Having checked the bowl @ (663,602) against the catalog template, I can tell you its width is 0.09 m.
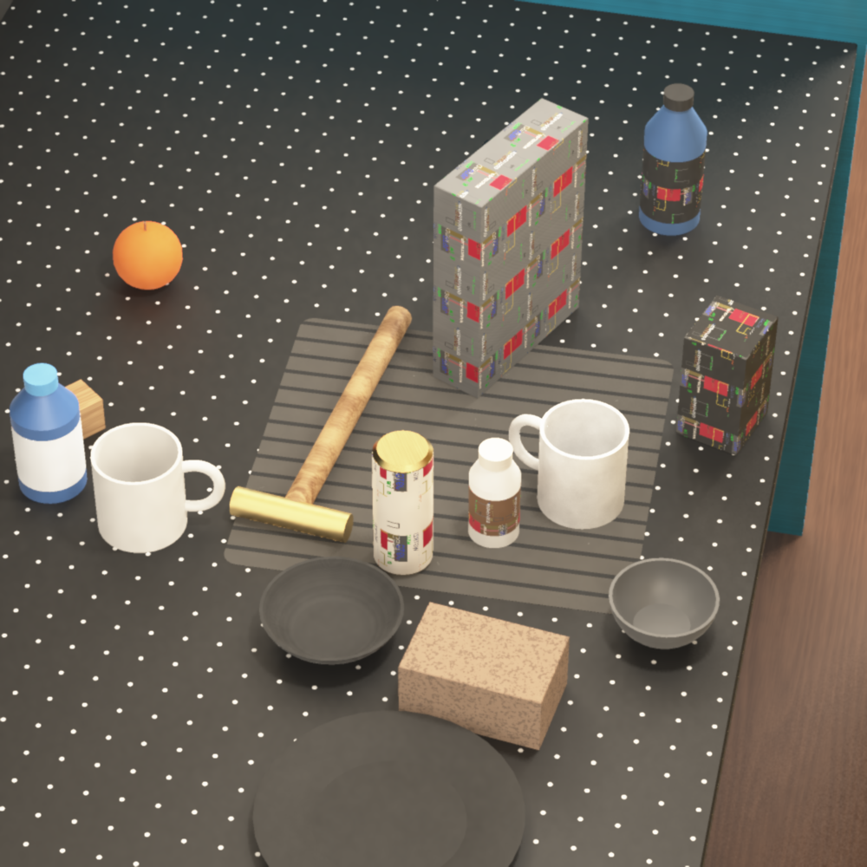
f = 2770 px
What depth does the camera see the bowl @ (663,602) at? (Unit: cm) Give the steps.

Physical size ≈ 9.0 cm (your figure)
Edge pixels: (610, 603), (719, 603)
Size in the image = 719 − 610 = 109 px
Depth = focal length × physical size ÷ size in the image = 2770 × 9.0 ÷ 109 = 228.7 cm
